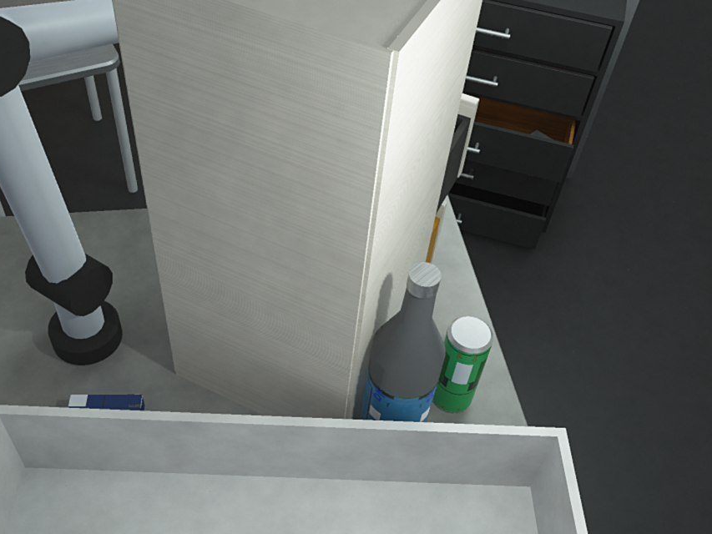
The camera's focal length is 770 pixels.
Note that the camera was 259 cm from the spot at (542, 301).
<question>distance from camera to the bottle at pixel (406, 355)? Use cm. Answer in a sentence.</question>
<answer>That's 90.9 cm.</answer>
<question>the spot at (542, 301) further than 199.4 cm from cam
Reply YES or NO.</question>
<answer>YES</answer>
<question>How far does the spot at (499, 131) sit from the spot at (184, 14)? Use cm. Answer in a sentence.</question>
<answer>It comes to 181.9 cm.</answer>
